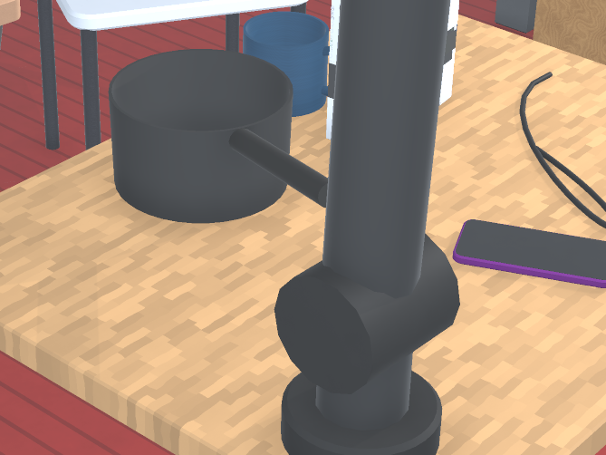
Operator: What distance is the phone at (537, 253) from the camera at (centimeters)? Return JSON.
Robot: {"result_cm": 144.3}
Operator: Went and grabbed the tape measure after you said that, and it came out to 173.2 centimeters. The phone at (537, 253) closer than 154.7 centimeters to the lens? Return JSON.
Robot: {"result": false}
